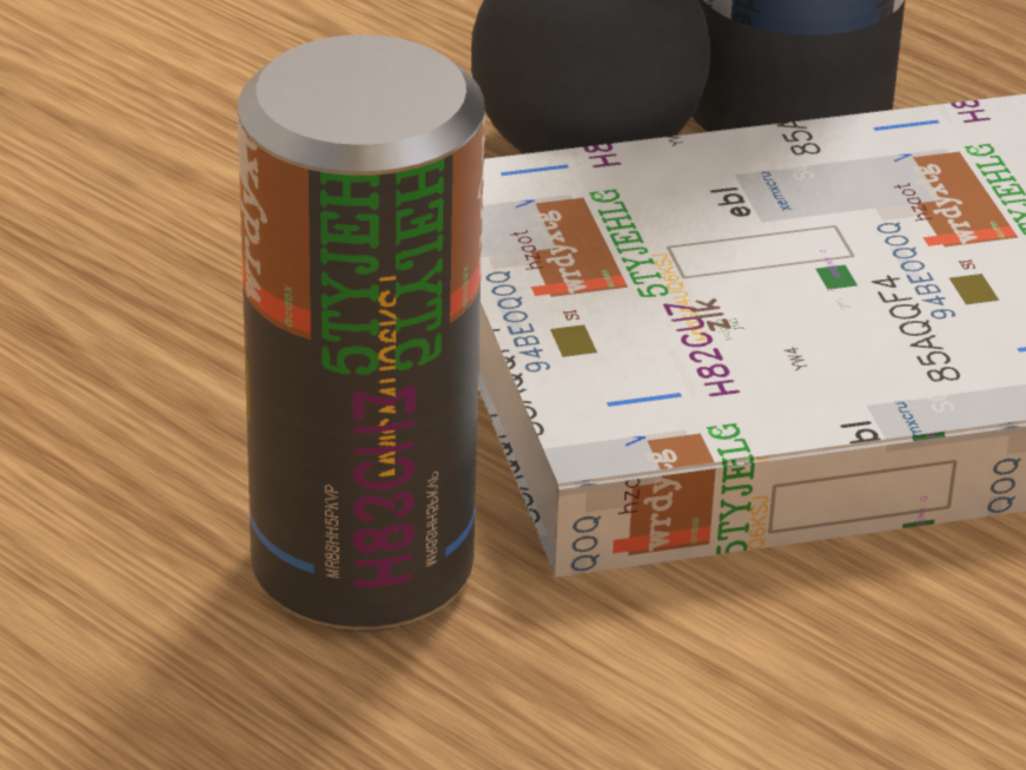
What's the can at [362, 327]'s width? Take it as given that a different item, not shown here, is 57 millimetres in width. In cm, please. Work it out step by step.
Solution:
Distance: about 69.6 cm
Edges: (244, 333), (478, 333)
Apparent span = 478 - 244 = 234 px
Focal length: about 3150 px
Actual span = distance * apparent span / focal length = 69.6 * 234 / 3150 = 5.2 cm
